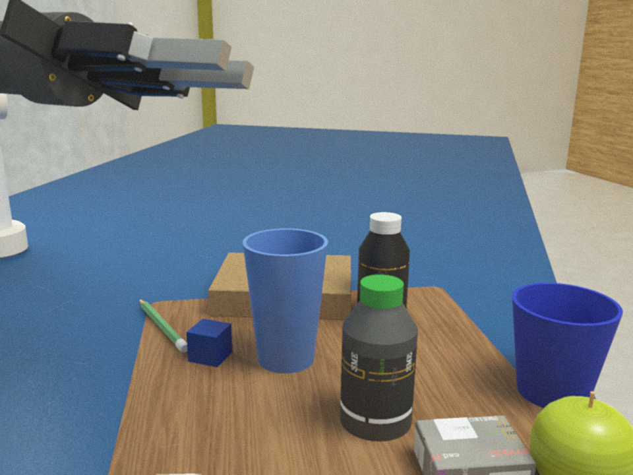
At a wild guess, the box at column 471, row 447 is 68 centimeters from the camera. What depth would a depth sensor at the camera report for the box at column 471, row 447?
39.9 centimeters
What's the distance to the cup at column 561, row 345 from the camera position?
45.6 centimeters
